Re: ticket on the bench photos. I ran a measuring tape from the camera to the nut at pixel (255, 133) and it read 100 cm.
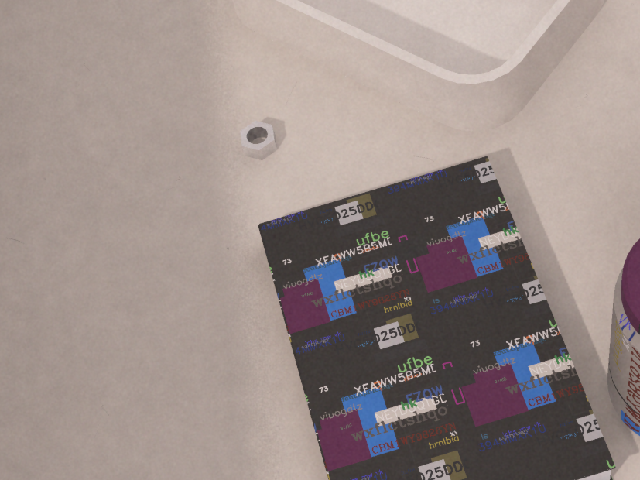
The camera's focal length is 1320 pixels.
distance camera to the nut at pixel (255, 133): 100 cm
